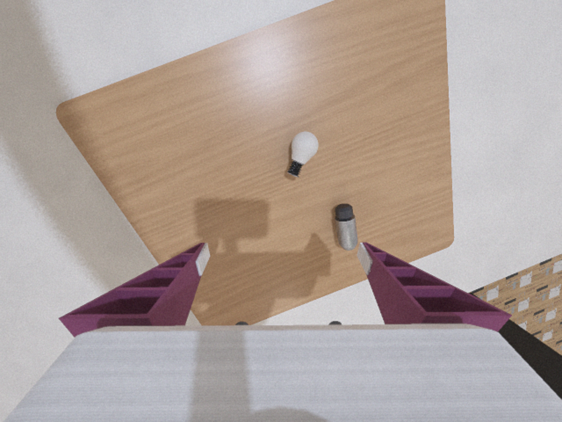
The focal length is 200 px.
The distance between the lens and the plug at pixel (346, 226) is 221mm.
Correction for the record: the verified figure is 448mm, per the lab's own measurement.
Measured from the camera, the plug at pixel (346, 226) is 448mm away.
